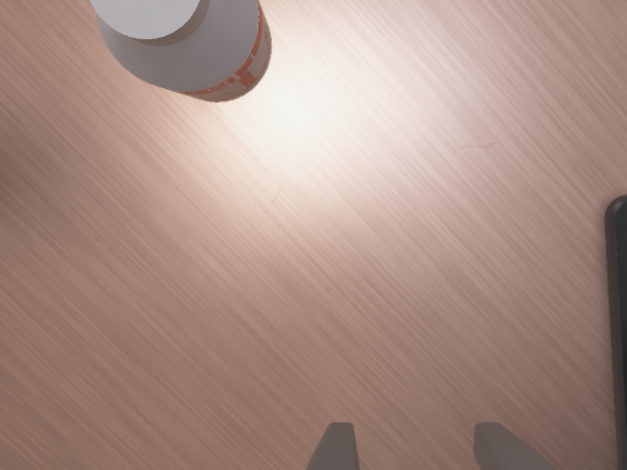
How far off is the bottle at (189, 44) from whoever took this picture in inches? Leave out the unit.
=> 6.9
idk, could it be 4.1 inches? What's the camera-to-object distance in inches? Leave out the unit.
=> 6.9
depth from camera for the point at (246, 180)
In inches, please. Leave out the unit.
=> 11.2
